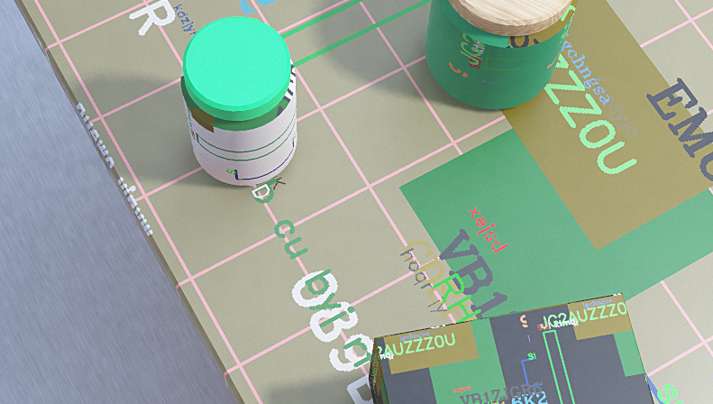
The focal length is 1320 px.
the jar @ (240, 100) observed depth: 676 millimetres
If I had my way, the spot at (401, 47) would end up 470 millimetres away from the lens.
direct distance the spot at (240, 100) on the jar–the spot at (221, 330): 134 millimetres
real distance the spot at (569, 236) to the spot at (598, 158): 54 millimetres
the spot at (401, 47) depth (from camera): 802 millimetres
